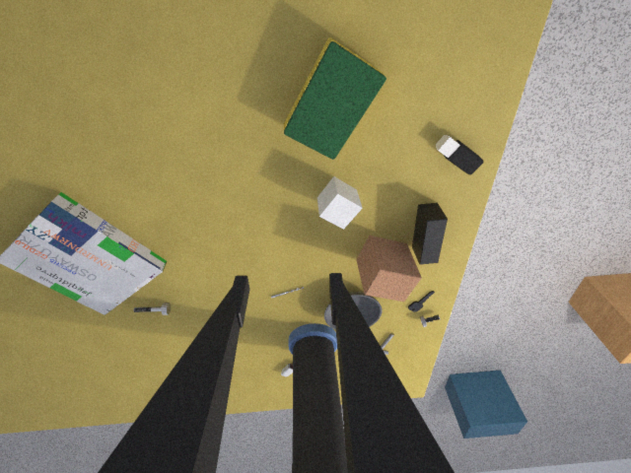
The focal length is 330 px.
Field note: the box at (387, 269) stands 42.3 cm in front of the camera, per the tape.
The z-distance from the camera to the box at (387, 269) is 42.3 cm.
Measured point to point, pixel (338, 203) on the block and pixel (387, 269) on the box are 11 cm apart.
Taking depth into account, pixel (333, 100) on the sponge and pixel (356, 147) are 7.5 cm apart.
